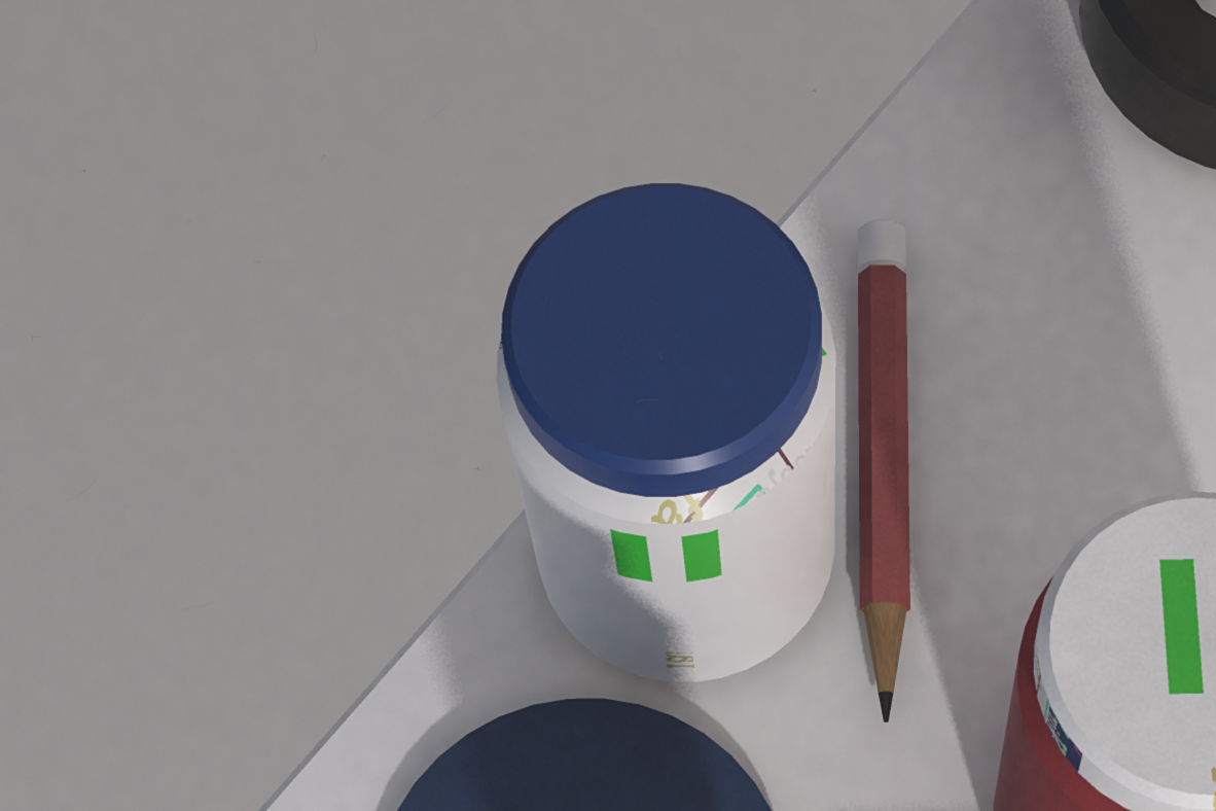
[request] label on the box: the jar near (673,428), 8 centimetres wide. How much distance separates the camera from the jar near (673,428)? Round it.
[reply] The depth is 74 centimetres.
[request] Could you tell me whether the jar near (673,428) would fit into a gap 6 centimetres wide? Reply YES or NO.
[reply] NO
